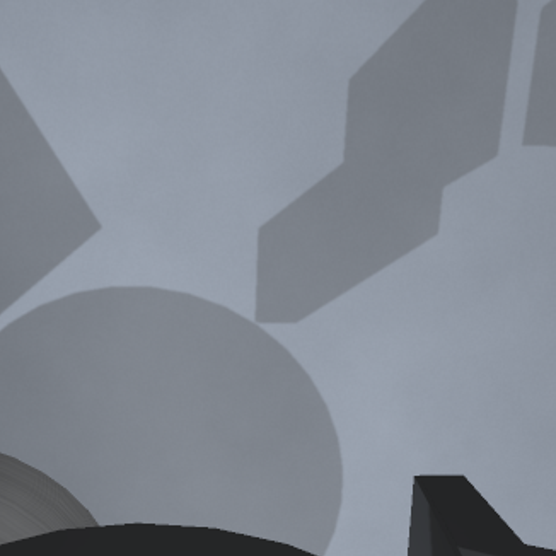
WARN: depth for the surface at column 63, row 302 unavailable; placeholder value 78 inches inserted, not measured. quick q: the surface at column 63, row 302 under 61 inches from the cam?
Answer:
Yes.
